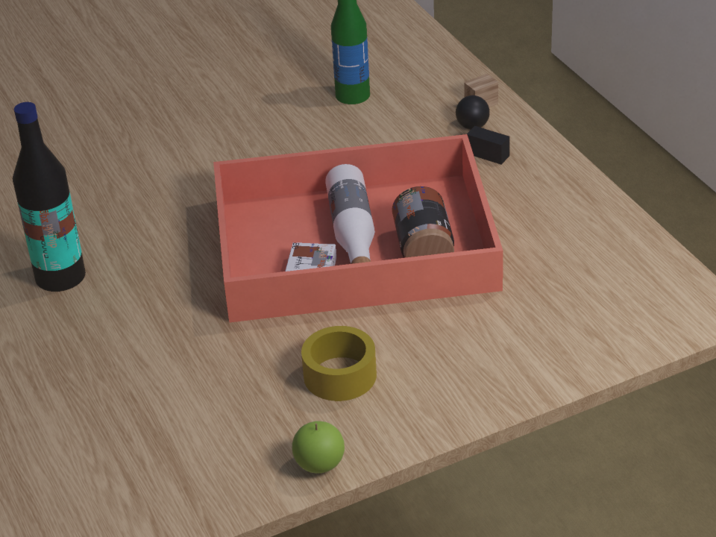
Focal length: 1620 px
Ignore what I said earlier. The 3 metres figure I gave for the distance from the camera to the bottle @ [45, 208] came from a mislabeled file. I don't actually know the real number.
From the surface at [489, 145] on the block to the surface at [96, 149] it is 0.7 metres.
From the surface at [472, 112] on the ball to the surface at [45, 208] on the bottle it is 0.7 metres.
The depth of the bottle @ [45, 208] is 2.3 metres.
